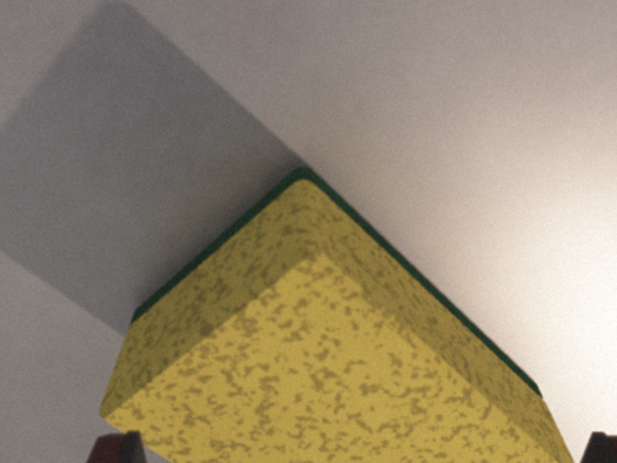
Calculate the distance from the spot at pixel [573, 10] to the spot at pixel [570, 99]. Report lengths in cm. around 1.9 centimetres
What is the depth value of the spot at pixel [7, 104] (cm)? around 13 centimetres
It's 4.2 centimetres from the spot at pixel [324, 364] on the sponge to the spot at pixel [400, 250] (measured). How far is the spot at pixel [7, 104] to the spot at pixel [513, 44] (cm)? around 10.8 centimetres
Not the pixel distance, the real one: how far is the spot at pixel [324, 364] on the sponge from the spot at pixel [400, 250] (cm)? 4.2 centimetres
